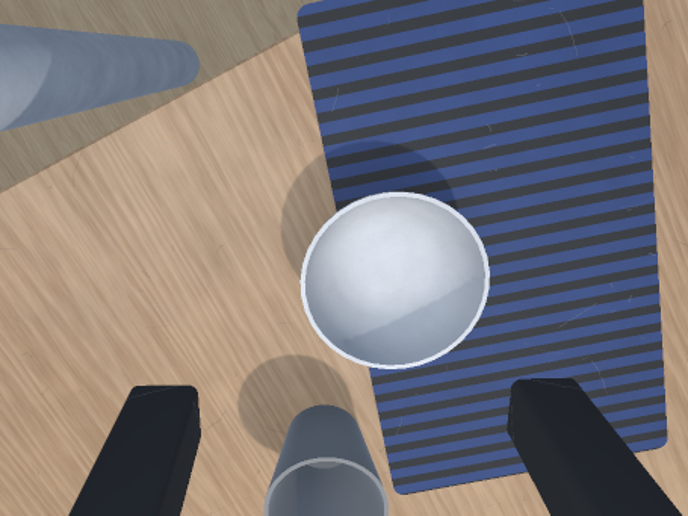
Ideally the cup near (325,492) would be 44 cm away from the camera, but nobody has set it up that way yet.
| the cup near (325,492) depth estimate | 48 cm |
